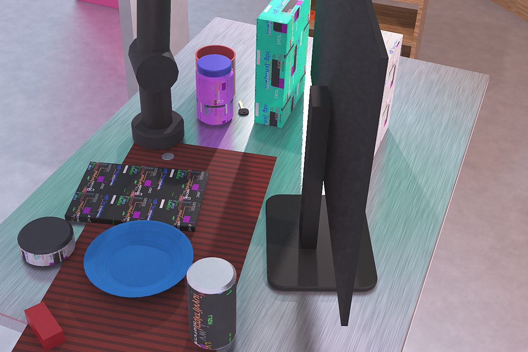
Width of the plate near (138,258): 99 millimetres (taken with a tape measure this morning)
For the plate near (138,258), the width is 99 millimetres.
